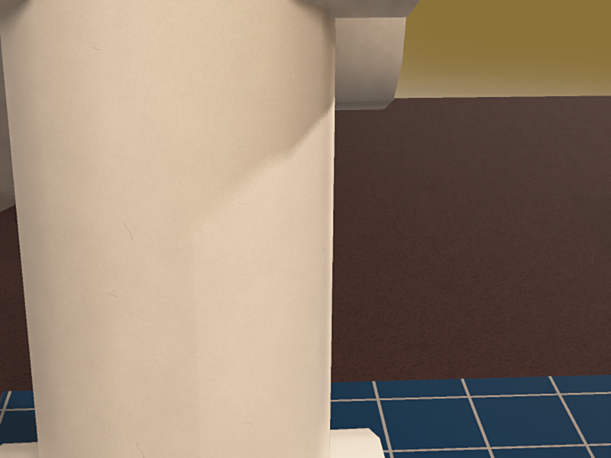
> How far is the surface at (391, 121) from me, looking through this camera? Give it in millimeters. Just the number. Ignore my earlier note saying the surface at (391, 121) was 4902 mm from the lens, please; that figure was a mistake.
4371
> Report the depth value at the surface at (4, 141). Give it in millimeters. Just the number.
3415
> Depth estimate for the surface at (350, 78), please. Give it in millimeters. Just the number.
399
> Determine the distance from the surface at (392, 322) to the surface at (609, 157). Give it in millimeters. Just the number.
1556
